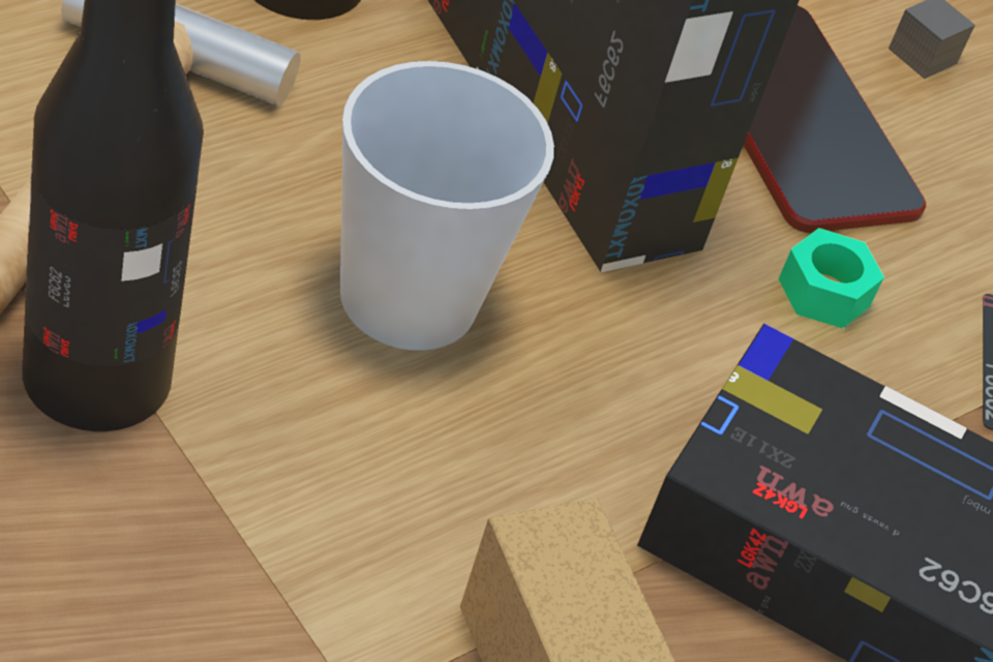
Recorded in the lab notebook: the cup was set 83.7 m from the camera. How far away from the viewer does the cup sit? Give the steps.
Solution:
83.7 m can't be right, so I'll go by the picture.
True size ≈ 7.7 cm
Edges: (341, 204), (529, 207)
Apparent size = sqrt((529 - 341)^2 + (207 - 204)^2) = 188 px
Focal length ≈ 2080 px
Depth = focal length * true size / apparent size = 2080 * 7.7 / 188 = 85.2 cm
